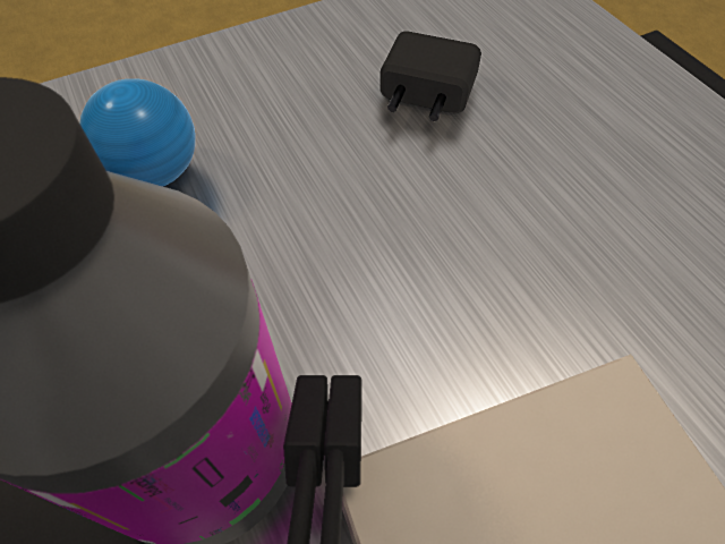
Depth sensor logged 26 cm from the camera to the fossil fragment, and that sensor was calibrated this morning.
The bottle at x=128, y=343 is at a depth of 8 cm.
